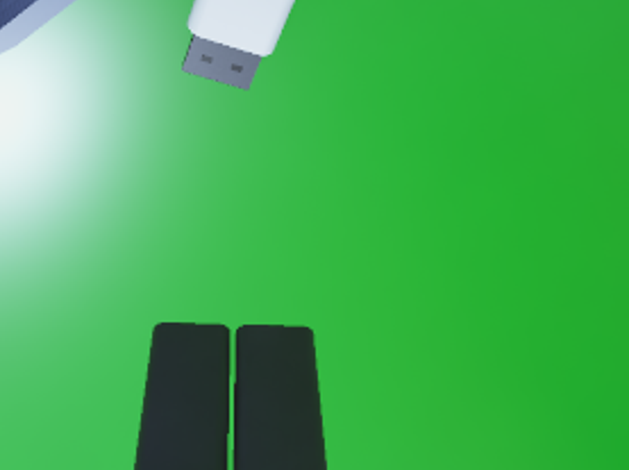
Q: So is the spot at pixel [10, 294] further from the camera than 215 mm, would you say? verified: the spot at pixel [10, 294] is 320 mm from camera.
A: yes
